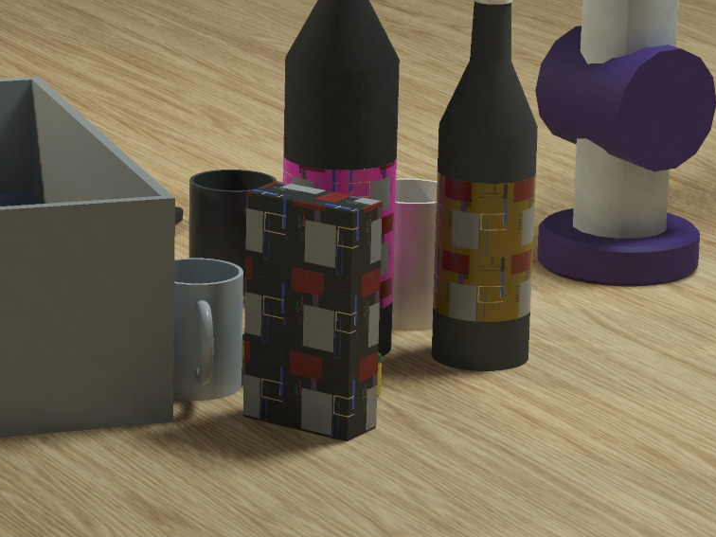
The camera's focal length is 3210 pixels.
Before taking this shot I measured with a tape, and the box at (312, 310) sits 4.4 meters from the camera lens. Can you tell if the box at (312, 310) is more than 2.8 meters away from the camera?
yep
